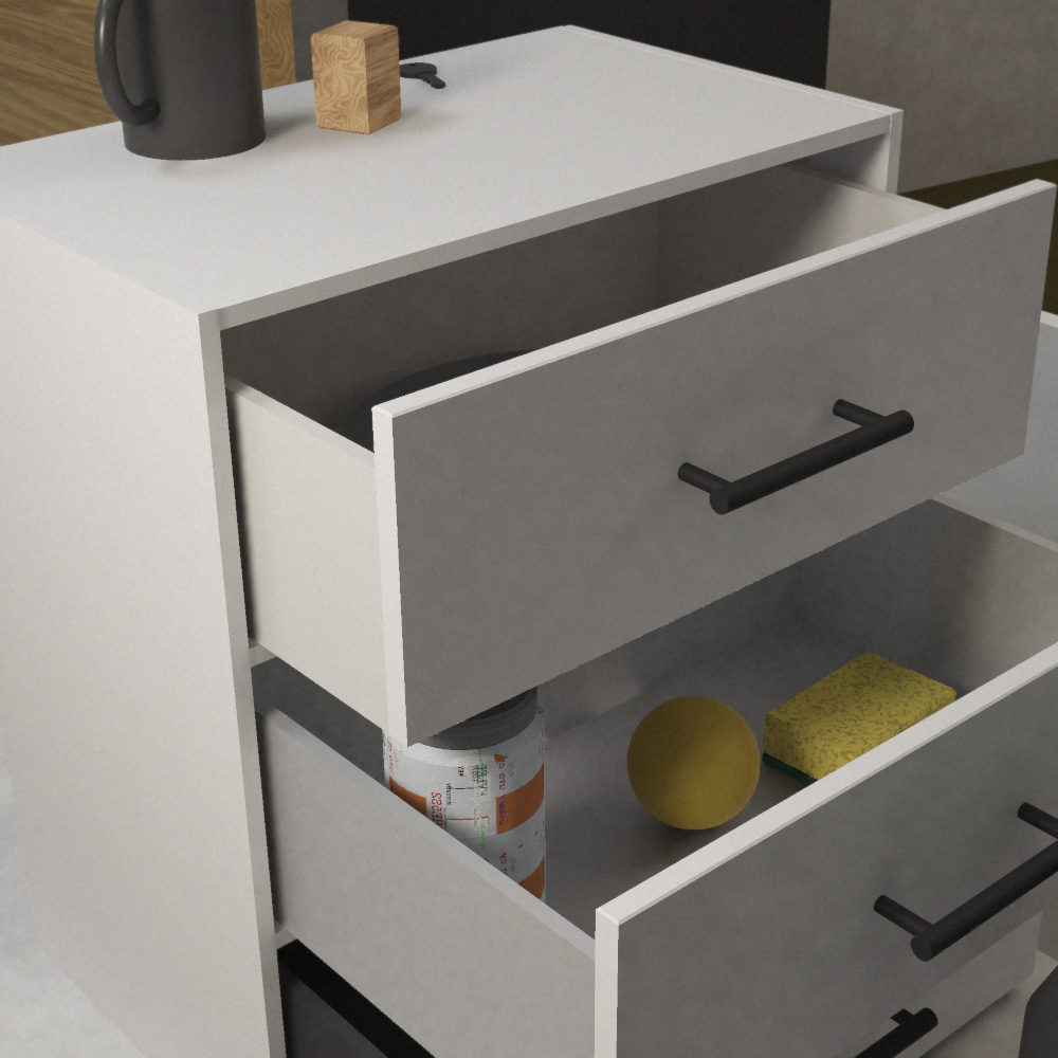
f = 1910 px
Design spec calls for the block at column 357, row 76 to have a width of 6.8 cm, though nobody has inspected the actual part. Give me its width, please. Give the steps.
Distance ~ 96.7 cm
Edge pixels: (313, 79), (399, 75)
Size in the image = sqrt((399 - 313)**2 + (79 - 75)**2) = 86 px
Physical size = distance * size in the image / focal length = 96.7 * 86 / 1910 = 4.4 cm
